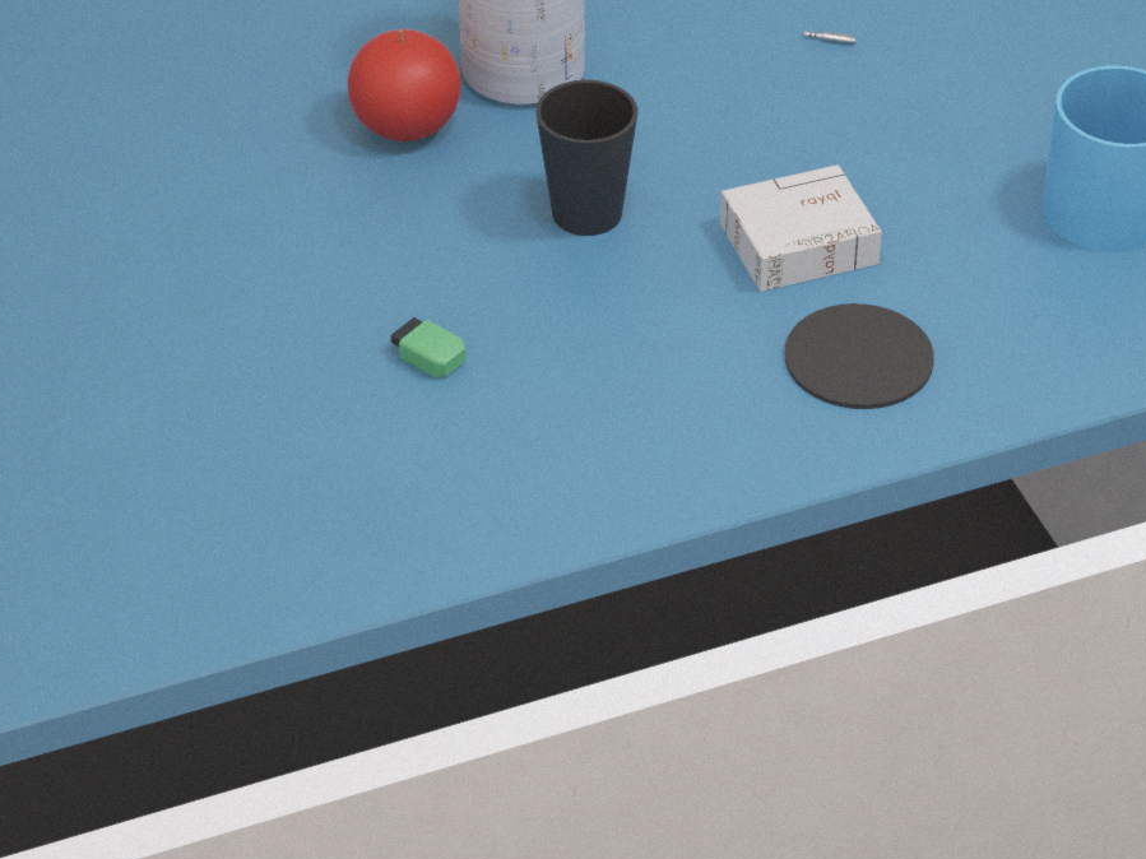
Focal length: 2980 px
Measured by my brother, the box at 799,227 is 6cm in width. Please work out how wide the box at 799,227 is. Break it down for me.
True span ≈ 6.0 cm, as given
So the width is 6.0 cm.
